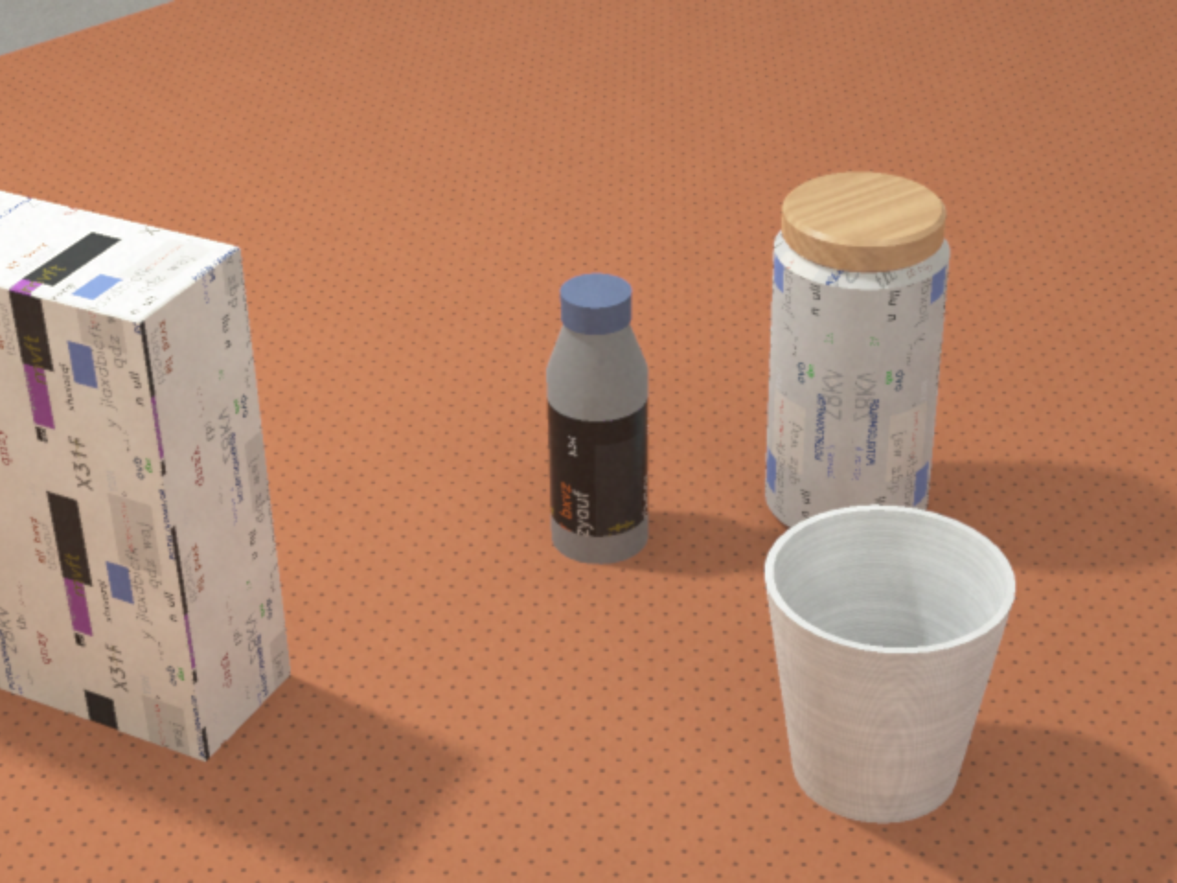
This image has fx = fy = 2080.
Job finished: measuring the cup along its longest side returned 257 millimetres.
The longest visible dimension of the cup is 257 millimetres.
